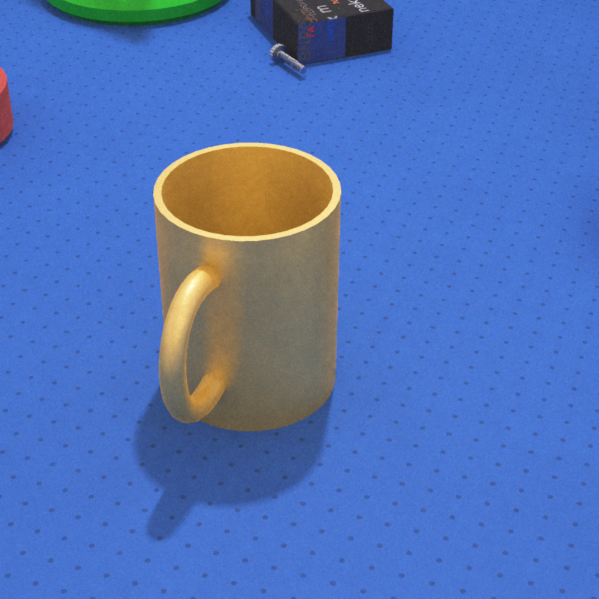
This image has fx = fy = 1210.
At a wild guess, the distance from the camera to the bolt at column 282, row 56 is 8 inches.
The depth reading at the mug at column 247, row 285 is 18 inches.
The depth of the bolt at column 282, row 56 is 30 inches.
